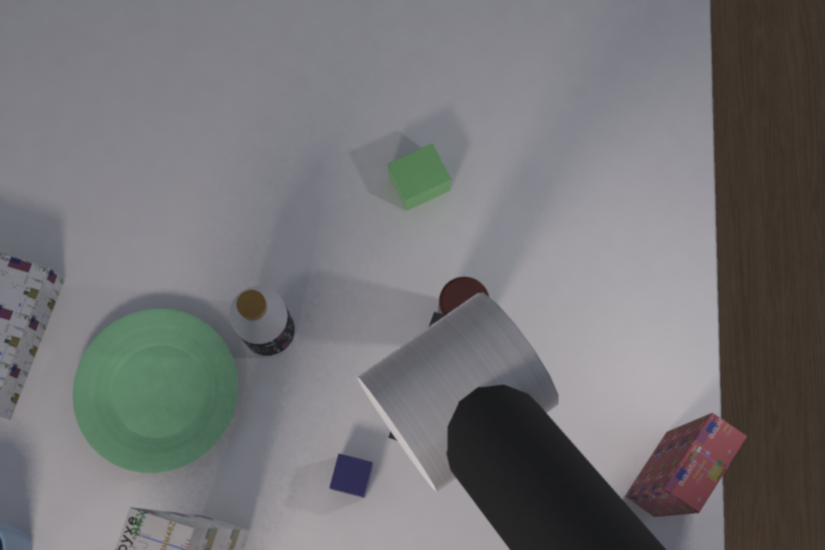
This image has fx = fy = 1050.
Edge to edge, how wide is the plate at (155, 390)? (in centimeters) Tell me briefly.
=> The width of the plate at (155, 390) is 18.5 cm.
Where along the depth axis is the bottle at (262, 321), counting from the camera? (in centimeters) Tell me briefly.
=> The depth of the bottle at (262, 321) is 108.9 cm.
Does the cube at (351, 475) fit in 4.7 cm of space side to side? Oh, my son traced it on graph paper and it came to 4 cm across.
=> yep
